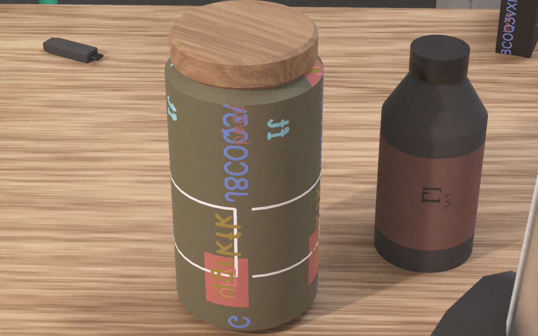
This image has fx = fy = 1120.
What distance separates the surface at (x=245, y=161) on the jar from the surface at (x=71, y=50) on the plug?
Roughly 35.5 centimetres.
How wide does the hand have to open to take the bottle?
I'd say 5.4 centimetres.
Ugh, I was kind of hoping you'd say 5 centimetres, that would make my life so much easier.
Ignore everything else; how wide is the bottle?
I'd say 5.4 centimetres.
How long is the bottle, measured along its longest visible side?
Roughly 12.9 centimetres at its longest.
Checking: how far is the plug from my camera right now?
Roughly 82.4 centimetres from the viewpoint.
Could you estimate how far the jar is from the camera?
Roughly 50.6 centimetres.
